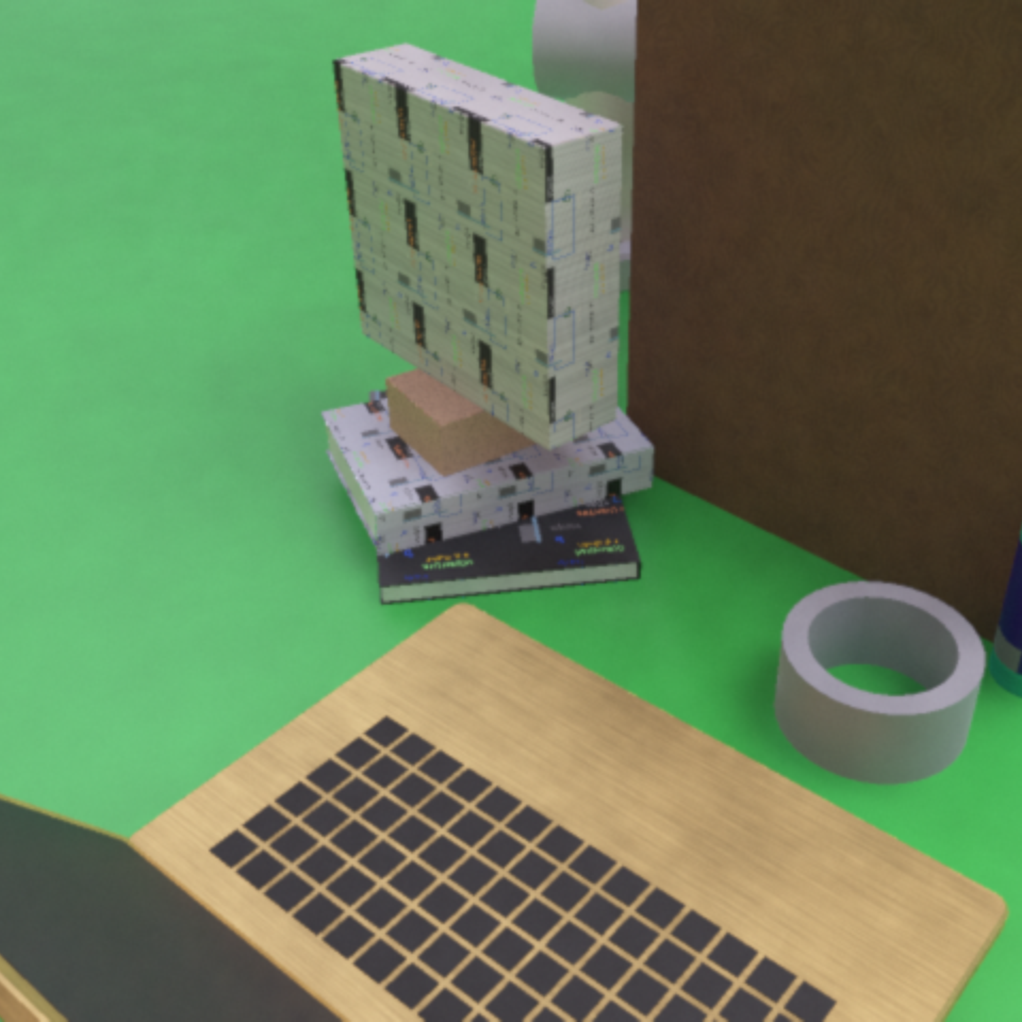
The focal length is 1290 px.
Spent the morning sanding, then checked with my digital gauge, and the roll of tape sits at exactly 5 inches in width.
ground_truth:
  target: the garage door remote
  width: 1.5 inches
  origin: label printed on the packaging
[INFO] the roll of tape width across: 5 inches
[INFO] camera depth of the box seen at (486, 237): 37 inches
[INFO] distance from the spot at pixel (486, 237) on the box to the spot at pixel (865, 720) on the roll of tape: 17 inches
